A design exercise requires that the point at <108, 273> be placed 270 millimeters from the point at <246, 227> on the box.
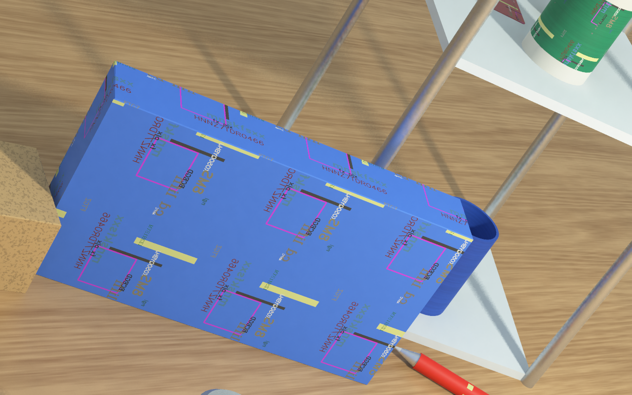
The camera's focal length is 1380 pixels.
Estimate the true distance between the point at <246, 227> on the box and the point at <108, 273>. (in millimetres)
122 millimeters.

